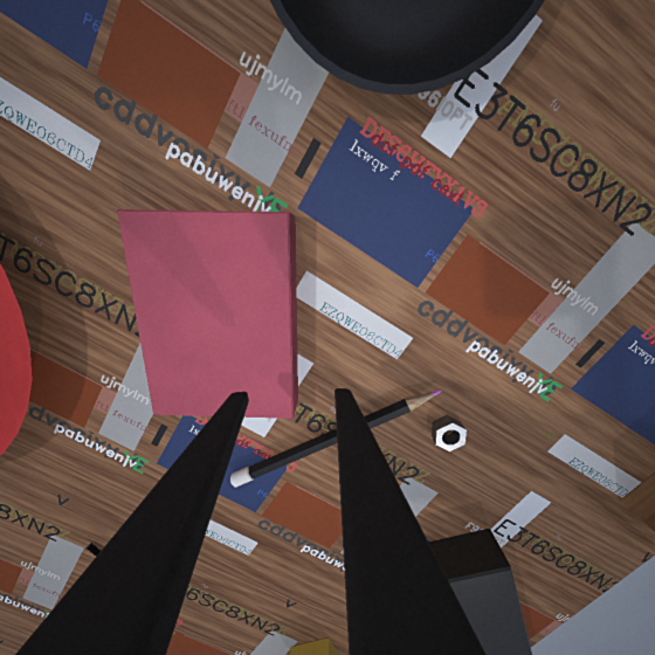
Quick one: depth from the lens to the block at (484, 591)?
168mm
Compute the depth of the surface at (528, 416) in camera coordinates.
164mm
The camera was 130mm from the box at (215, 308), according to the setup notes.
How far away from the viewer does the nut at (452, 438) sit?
166mm
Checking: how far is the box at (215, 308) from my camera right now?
130mm
